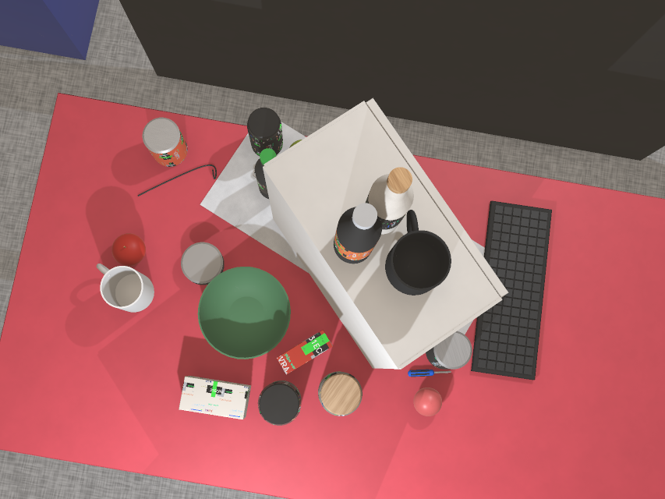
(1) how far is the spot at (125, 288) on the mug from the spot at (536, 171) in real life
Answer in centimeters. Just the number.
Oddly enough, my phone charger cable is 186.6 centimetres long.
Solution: 145.1
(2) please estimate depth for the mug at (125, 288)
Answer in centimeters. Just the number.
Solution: 158.4
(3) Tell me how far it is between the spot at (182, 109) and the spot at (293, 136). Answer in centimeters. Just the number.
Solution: 94.7
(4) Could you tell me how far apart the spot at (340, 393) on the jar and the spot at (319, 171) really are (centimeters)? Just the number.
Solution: 47.6
